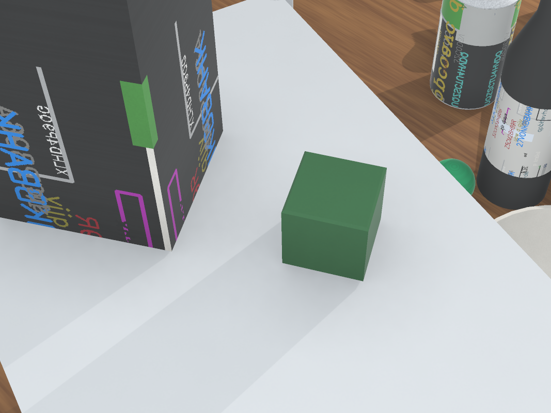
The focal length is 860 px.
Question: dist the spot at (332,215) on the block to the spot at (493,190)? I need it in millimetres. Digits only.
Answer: 431

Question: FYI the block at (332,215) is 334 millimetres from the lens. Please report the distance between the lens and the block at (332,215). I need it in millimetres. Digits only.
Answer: 334

